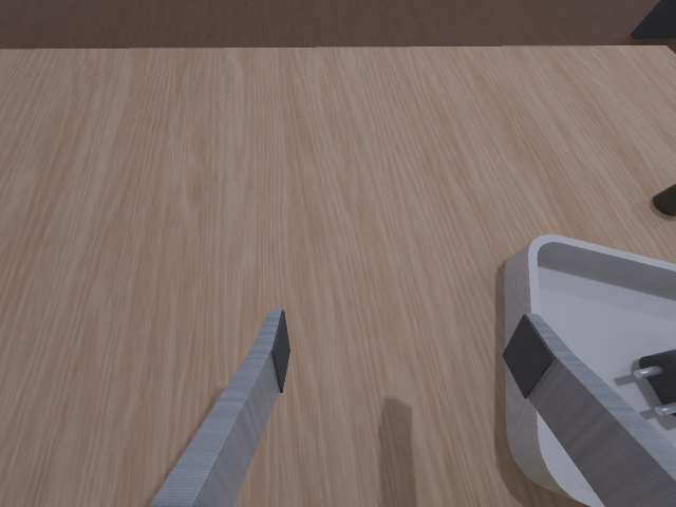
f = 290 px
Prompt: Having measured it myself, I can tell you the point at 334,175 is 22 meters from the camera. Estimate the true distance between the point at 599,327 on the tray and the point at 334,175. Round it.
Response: 0.21 meters

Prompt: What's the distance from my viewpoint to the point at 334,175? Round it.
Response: 22 meters can't be right. It looks like about 0.23 meters.

